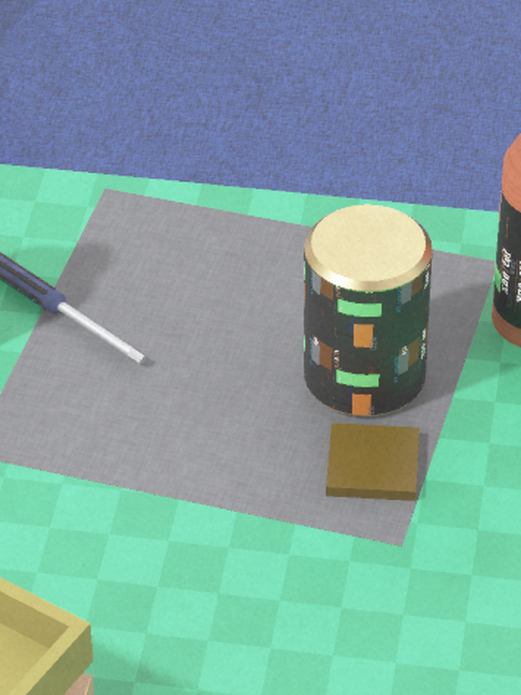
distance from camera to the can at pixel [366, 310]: 152 cm
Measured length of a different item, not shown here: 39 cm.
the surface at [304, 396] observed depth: 160 cm
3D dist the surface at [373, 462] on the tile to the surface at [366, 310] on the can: 9 cm
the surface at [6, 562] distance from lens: 150 cm
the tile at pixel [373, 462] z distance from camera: 155 cm
